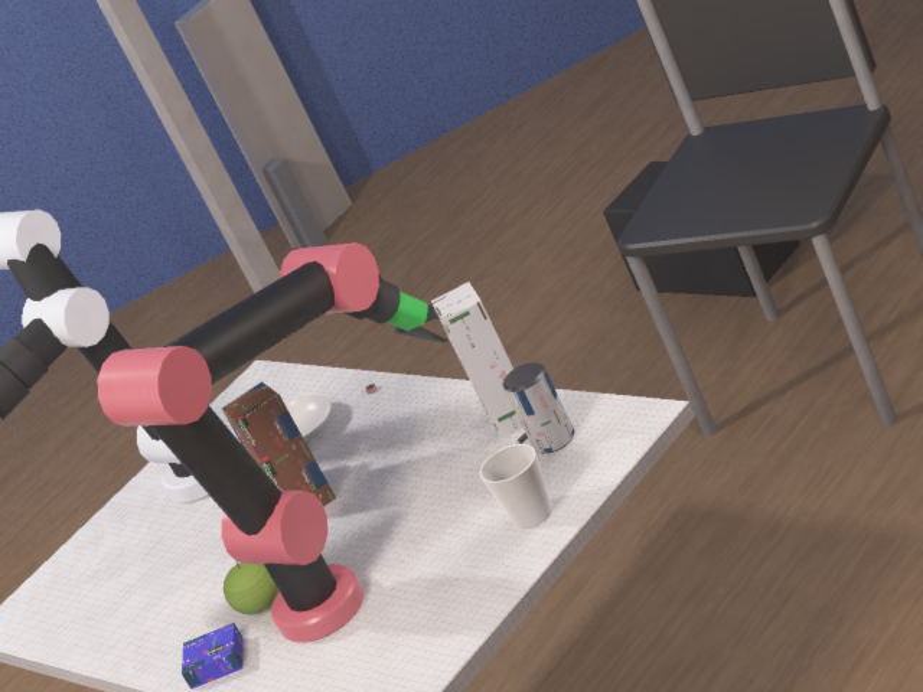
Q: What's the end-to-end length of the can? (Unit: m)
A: 0.13 m
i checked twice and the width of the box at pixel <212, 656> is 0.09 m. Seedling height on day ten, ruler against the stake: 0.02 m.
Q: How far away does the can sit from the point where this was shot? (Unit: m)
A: 3.17 m
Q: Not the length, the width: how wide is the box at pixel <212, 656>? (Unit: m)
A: 0.09 m
